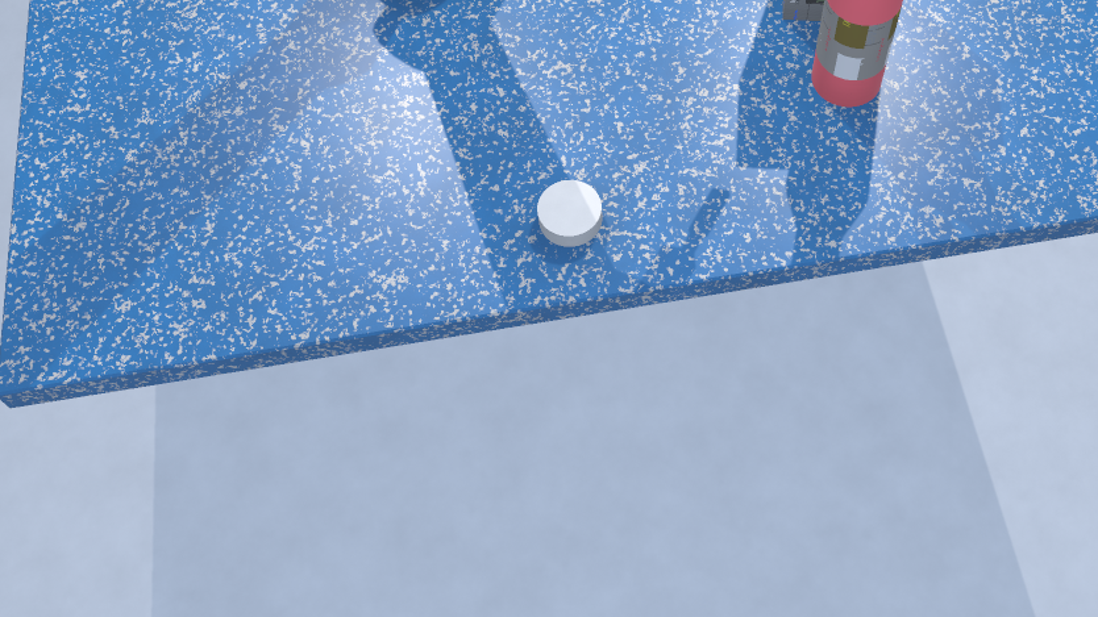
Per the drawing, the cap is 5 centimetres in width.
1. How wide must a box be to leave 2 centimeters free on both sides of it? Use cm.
9 centimeters
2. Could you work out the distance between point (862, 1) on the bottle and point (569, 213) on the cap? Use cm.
28.1 centimeters
